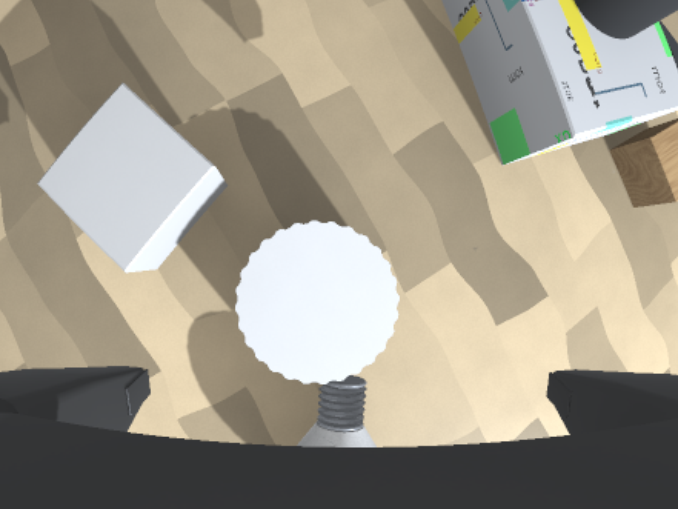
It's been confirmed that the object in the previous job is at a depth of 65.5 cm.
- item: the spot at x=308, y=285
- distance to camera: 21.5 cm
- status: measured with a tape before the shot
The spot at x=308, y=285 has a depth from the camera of 21.5 cm.
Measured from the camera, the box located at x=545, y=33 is 19.2 cm away.
